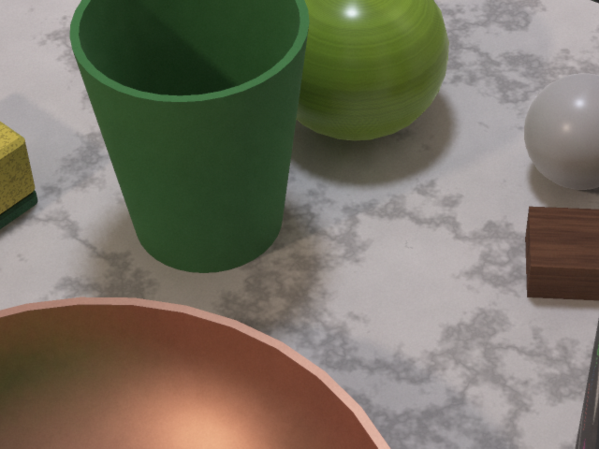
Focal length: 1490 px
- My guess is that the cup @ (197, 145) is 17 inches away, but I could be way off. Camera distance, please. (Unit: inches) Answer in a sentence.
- The cup @ (197, 145) has a depth from the camera of 18.9 inches.
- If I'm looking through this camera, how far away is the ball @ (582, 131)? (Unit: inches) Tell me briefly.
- Measured from the camera, the ball @ (582, 131) is 20.9 inches away.
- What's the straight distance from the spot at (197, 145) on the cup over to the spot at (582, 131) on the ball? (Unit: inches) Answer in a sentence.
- A string stretched from the spot at (197, 145) on the cup to the spot at (582, 131) on the ball would measure 5.6 inches.
